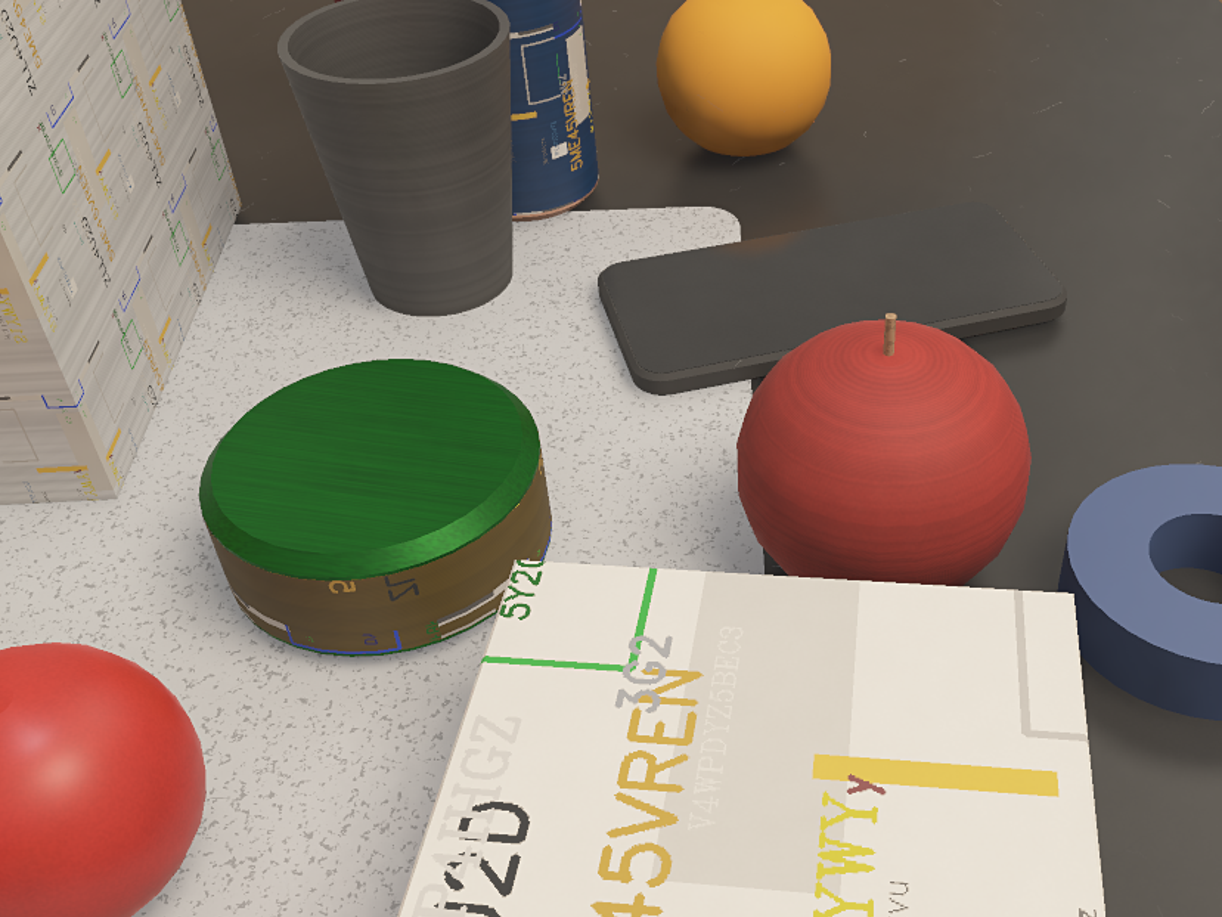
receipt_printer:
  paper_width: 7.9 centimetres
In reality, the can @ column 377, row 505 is 8 centimetres wide.
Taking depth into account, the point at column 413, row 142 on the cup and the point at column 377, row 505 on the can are 13 centimetres apart.
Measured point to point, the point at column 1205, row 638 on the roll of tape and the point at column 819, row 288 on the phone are 18.3 centimetres apart.
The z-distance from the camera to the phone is 44.2 centimetres.
